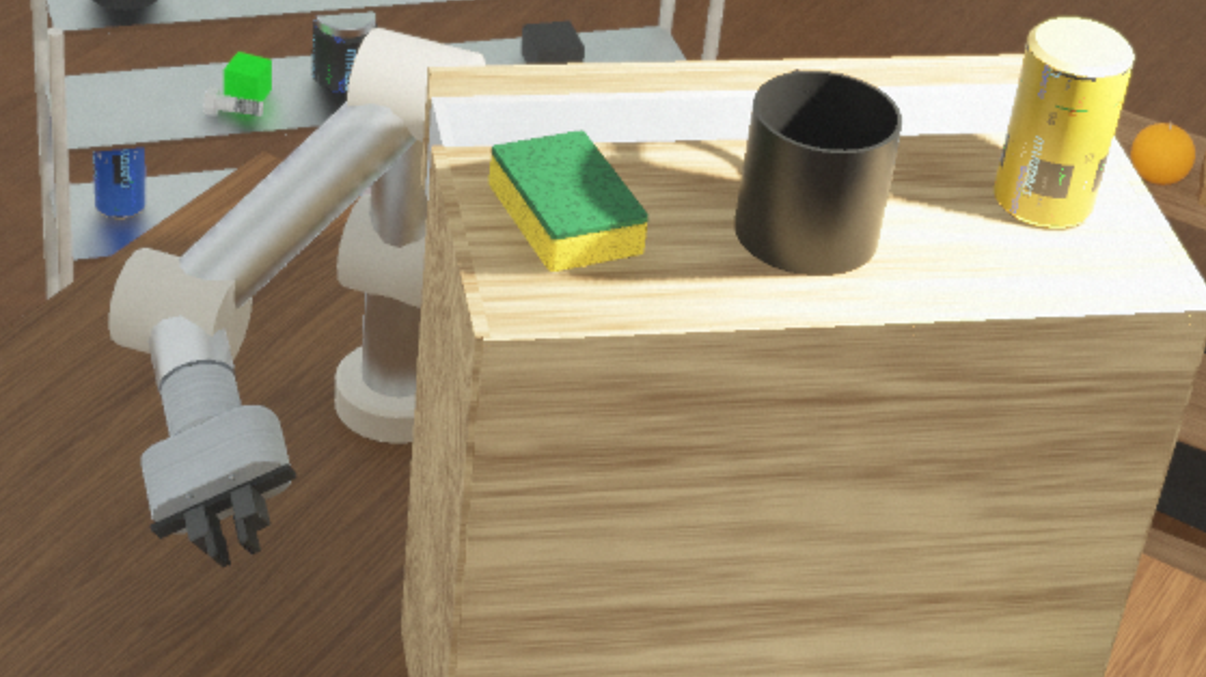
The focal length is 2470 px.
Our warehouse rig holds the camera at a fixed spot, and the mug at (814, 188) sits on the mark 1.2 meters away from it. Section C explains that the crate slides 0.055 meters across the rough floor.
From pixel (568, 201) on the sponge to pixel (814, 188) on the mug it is 0.12 meters.
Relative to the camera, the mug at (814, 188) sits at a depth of 1.2 meters.
